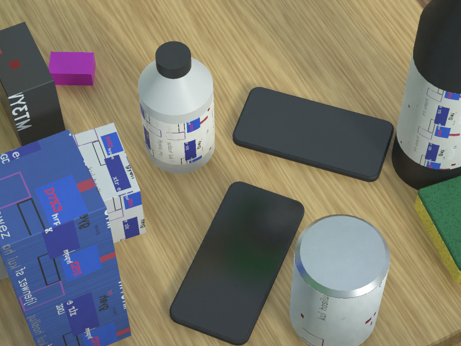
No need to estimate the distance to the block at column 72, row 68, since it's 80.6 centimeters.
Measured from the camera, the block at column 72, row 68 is 80.6 centimeters away.
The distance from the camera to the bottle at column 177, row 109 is 71.5 centimeters.
